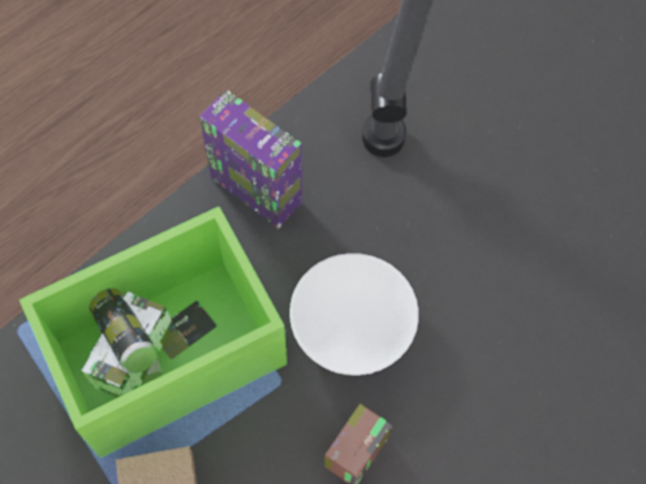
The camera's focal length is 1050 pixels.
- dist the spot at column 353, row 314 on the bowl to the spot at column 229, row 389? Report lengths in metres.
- approx. 0.22 metres
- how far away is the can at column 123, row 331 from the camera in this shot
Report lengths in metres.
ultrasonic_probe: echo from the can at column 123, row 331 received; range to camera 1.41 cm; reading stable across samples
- About 1.41 metres, going by the photo. Is 1.41 cm a typo?
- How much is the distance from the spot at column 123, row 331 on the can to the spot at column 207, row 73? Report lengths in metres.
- approx. 1.43 metres
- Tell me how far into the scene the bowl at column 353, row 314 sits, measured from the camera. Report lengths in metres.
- approx. 1.59 metres
